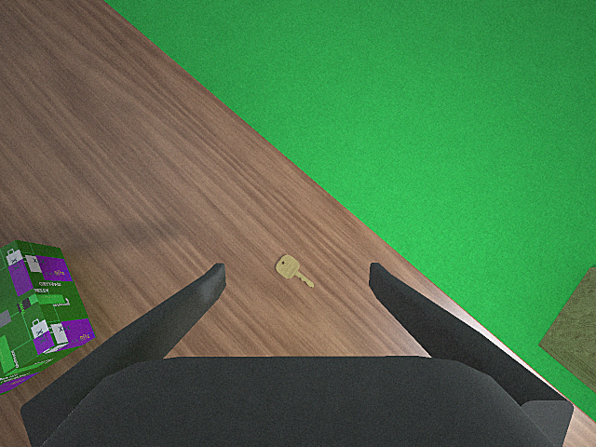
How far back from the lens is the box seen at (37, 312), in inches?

10.9

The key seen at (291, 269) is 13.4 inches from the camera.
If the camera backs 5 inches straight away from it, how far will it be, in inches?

18.4

